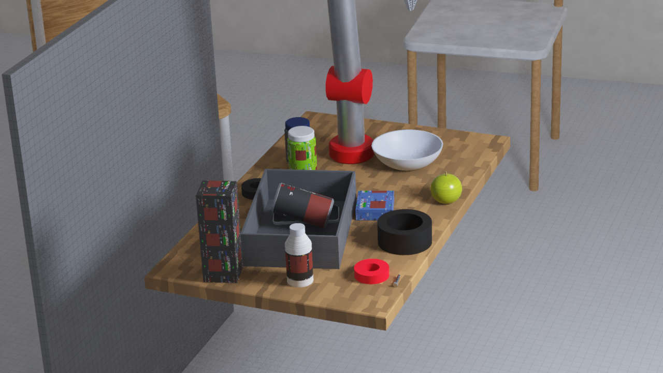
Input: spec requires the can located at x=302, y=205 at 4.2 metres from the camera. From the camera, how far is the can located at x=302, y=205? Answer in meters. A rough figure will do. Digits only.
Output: 3.4
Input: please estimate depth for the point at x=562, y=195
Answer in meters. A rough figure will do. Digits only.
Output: 4.9
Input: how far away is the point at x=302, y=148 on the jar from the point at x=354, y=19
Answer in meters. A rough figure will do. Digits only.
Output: 0.3
